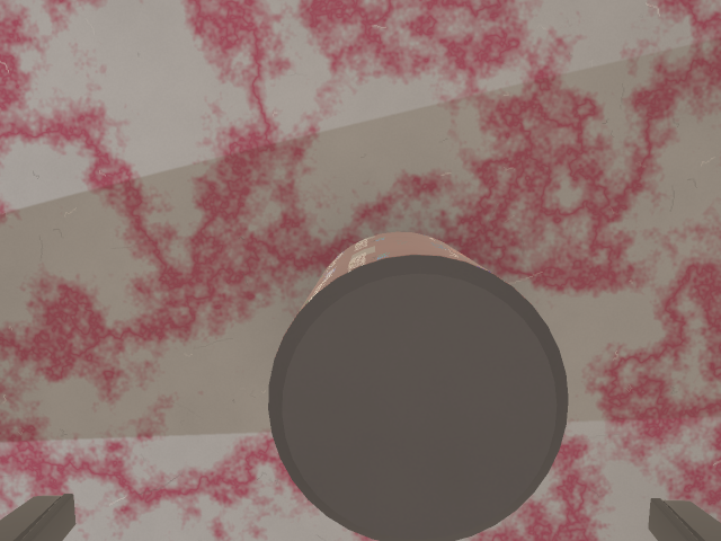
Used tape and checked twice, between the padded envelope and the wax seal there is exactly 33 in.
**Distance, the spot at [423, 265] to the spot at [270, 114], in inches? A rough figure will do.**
about 5 in

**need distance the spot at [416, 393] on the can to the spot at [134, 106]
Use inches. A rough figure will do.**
about 7 in

